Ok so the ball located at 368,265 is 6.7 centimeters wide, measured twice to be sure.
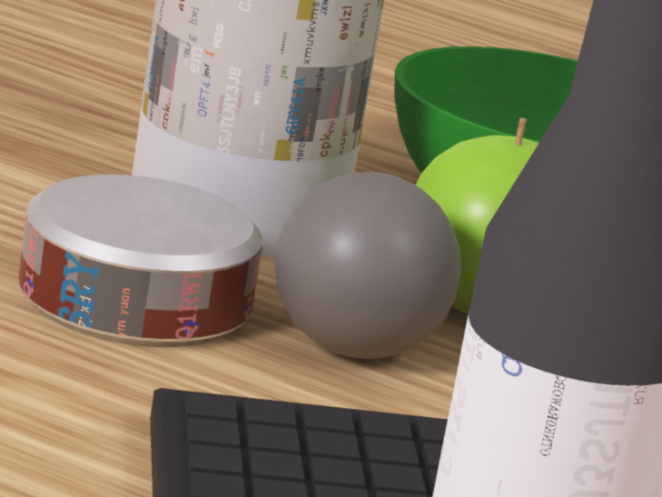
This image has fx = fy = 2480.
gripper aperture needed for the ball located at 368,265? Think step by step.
Actual size = 6.7 cm (given)
Answer: 6.7 cm
